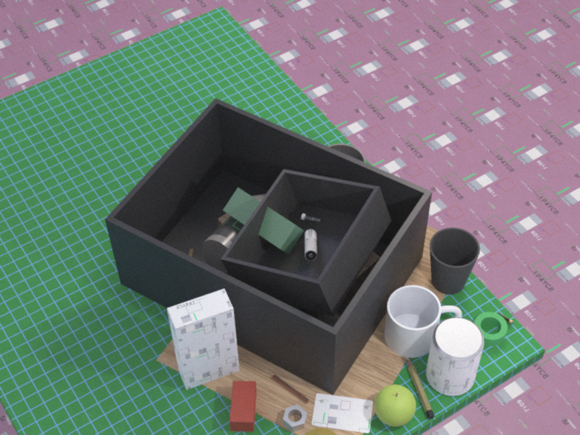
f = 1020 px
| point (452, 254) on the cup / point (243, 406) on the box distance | 0.43 m. |
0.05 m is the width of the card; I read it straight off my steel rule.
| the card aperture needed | 0.05 m. |
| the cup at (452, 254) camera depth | 1.63 m. |
